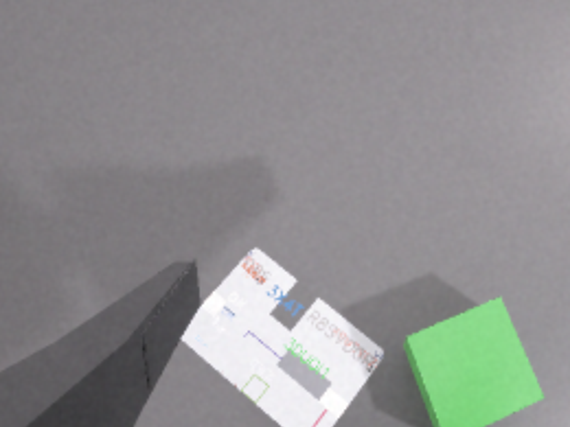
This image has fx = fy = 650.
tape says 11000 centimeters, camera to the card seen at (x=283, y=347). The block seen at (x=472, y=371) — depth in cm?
27.7 centimeters
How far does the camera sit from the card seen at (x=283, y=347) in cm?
That 11000 centimeters doesn't fit this picture. I'd estimate 33.6 centimeters.
